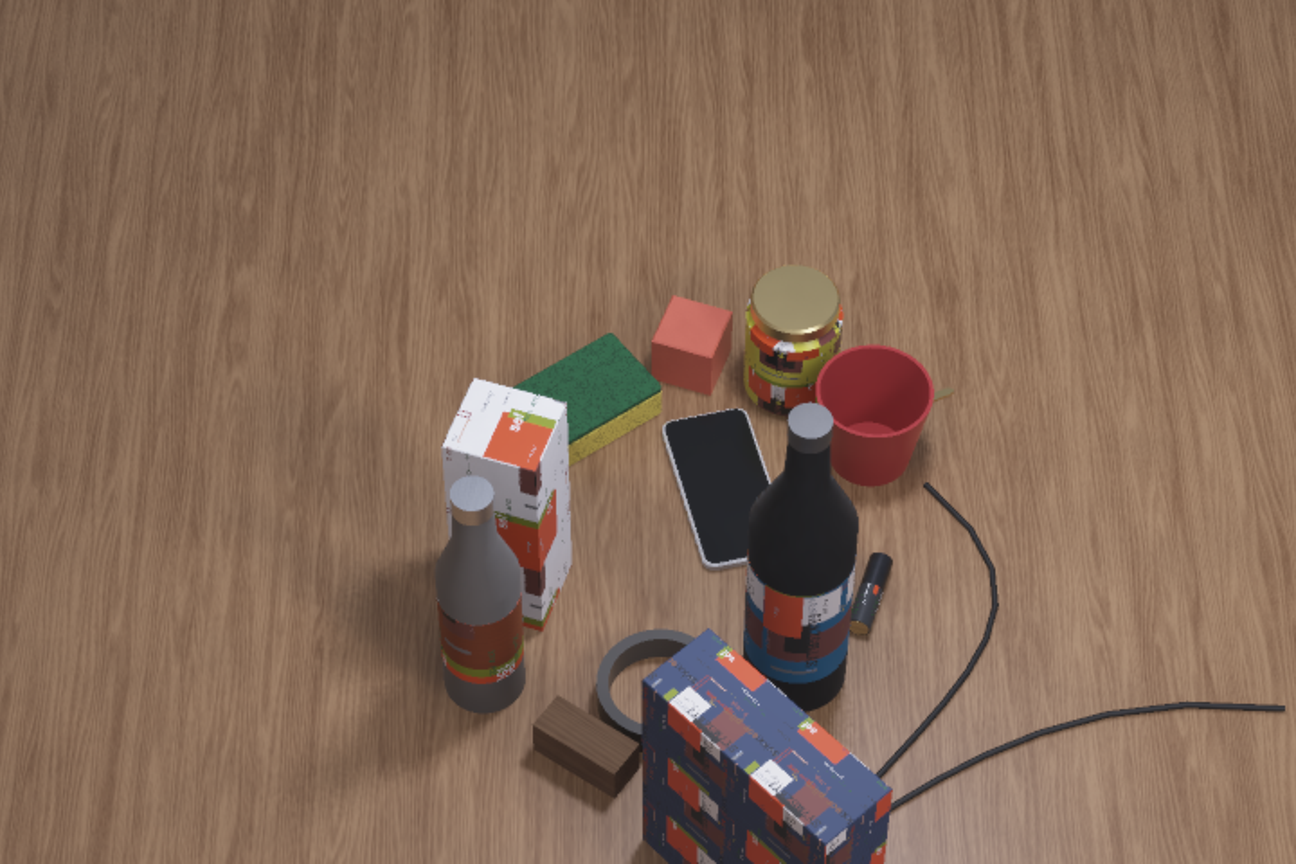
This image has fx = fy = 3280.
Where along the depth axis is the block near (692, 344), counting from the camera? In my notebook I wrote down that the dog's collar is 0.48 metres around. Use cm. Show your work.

Real span: about 6.0 cm
Endpoints: (655, 335), (728, 355)
Apparent span = sqrt((728 - 655)^2 + (355 - 335)^2) = 76 px
Distance = focal length * real span / apparent span = 3280 * 6.0 / 76 = 258.9 cm
